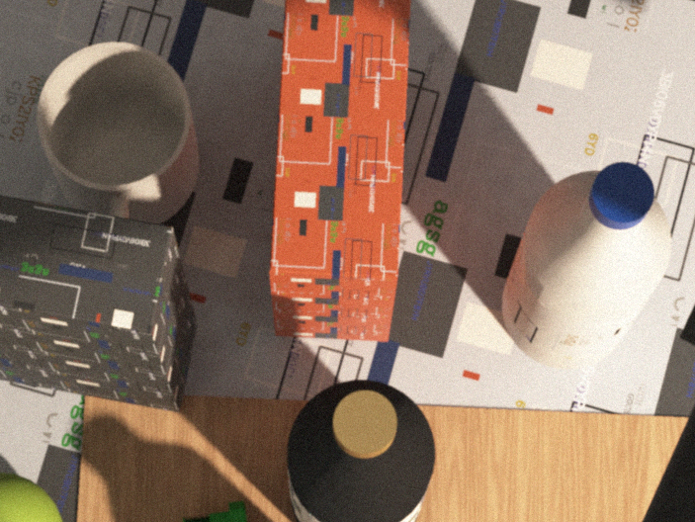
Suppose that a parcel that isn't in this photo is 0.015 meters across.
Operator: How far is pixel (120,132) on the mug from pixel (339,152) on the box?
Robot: 0.24 meters.
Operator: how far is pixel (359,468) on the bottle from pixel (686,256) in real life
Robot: 0.36 meters.
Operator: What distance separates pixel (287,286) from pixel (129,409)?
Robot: 0.19 meters.
